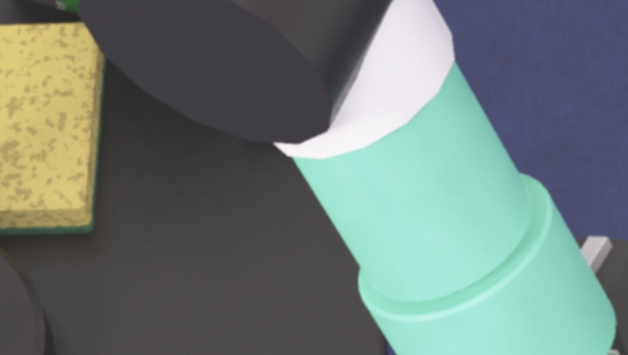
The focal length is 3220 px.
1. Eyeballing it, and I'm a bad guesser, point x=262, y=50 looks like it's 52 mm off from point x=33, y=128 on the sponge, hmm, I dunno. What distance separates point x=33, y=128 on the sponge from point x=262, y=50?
~501 mm
